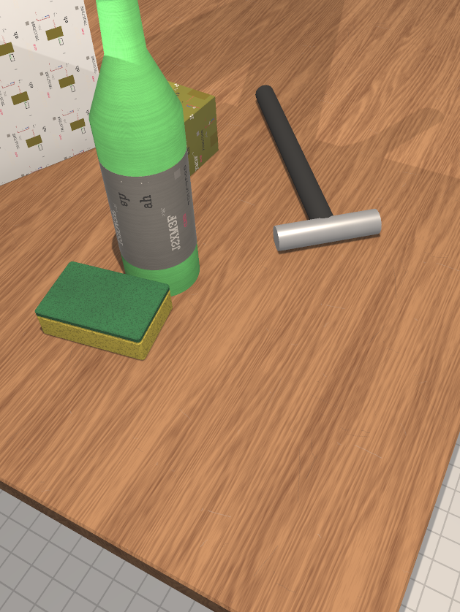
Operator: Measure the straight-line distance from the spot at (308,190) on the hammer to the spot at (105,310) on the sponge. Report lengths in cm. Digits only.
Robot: 26.3
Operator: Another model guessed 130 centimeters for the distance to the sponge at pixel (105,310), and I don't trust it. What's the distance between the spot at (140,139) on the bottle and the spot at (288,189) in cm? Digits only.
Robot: 27.8
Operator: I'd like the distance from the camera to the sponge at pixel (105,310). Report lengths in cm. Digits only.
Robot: 57.5
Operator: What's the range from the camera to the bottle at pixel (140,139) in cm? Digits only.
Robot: 48.6
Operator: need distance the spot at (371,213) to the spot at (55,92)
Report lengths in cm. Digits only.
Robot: 38.1
